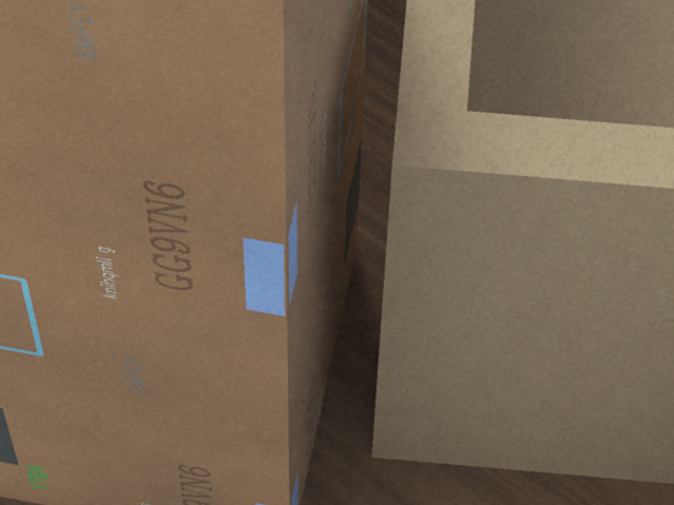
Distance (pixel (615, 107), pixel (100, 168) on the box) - 7.9 inches
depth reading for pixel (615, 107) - 20.1 inches
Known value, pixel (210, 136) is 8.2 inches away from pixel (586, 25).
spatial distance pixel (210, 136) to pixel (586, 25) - 8.2 inches
